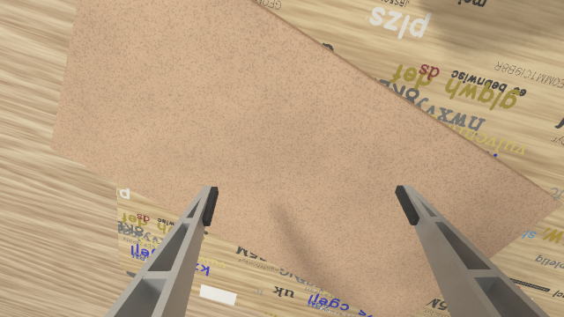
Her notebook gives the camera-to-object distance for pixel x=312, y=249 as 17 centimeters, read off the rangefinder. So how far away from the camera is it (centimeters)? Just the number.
17
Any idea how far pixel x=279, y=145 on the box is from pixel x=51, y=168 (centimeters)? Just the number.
18
